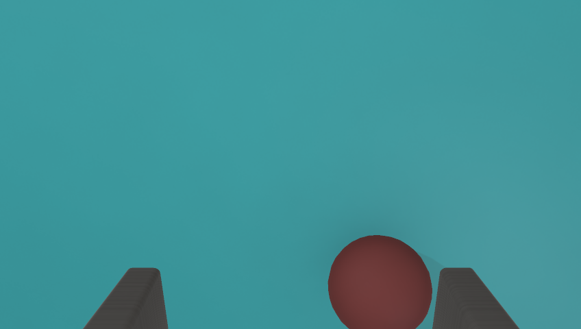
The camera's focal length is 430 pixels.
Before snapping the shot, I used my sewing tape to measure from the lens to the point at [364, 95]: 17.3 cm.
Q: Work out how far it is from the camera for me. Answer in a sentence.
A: In camera coordinates, the point at [364, 95] has a depth of 17.3 cm.
